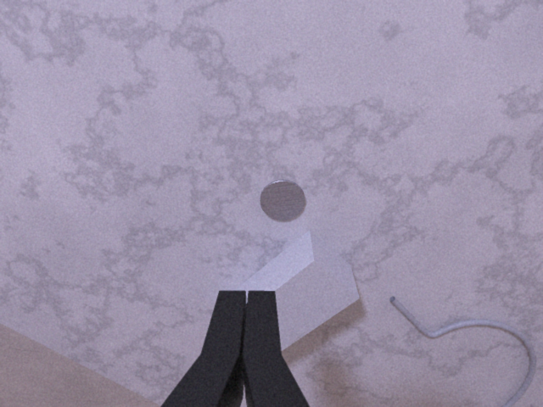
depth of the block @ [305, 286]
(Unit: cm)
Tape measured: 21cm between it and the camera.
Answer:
21 cm
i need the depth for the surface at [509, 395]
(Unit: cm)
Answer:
approximately 30.3 cm
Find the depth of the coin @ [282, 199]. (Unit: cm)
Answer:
approximately 21.4 cm
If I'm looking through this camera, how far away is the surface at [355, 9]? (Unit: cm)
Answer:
approximately 16.9 cm
